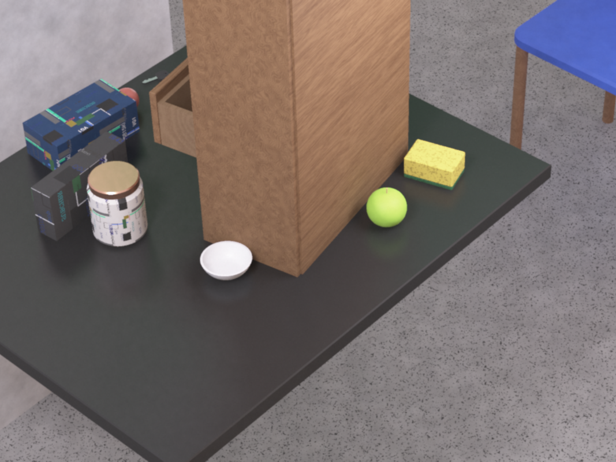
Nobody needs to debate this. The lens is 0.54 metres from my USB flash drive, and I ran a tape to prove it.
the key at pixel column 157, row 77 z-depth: 2.98 metres
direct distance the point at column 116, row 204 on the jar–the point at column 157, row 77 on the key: 0.45 metres
